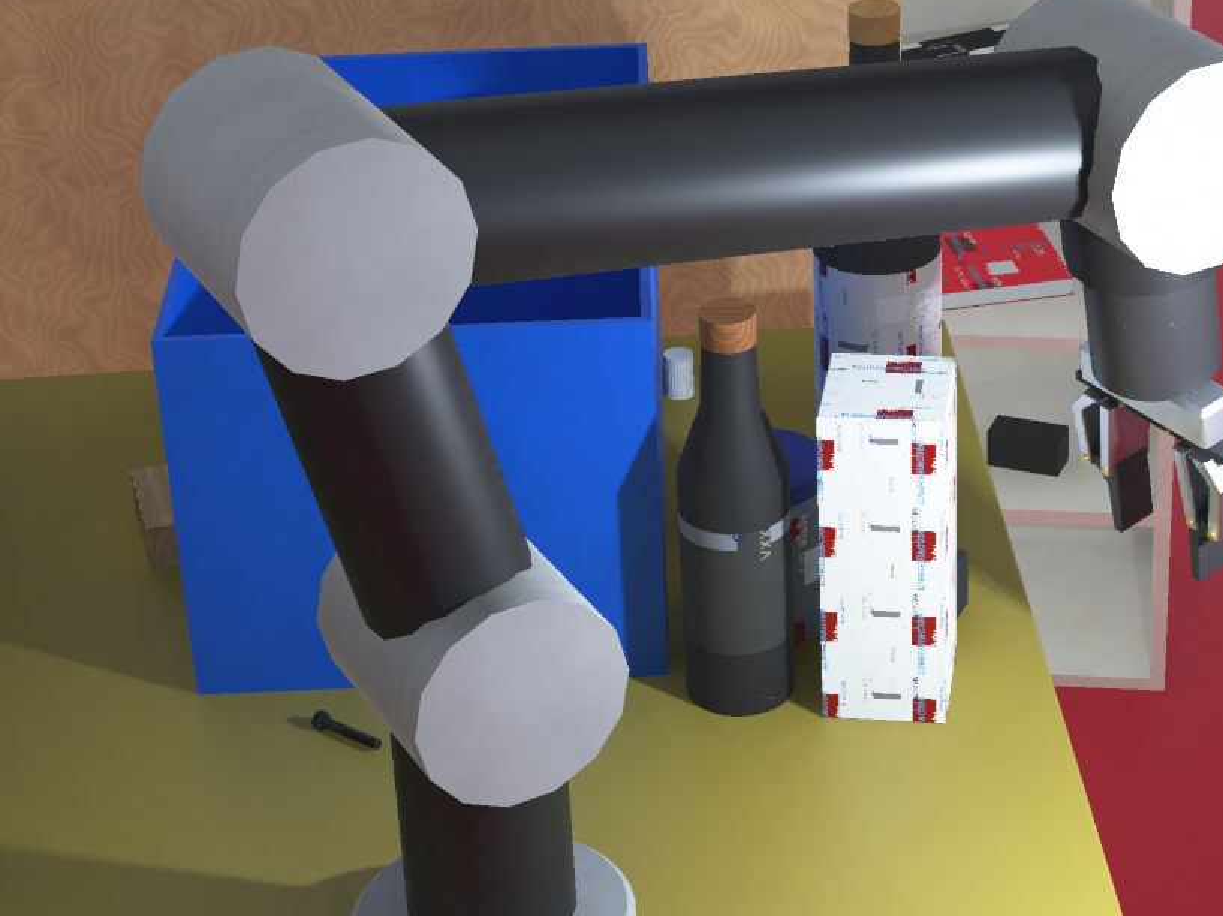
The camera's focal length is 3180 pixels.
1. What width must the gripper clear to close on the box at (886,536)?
0.07 m
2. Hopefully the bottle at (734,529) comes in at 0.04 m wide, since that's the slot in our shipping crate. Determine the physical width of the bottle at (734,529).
0.06 m
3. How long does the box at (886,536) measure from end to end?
0.2 m
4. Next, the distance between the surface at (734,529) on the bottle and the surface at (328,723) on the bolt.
0.25 m
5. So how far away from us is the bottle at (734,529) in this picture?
1.66 m
